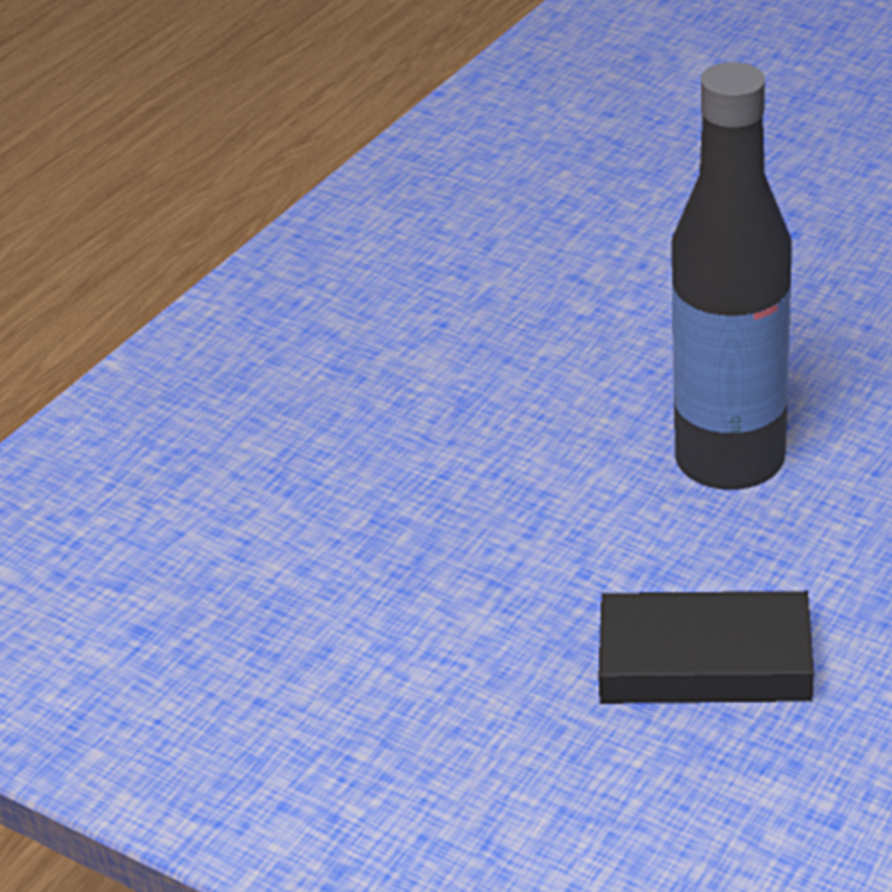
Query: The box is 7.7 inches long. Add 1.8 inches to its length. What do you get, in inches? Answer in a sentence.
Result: Going by the figure you gave, it's 9.5 inches.
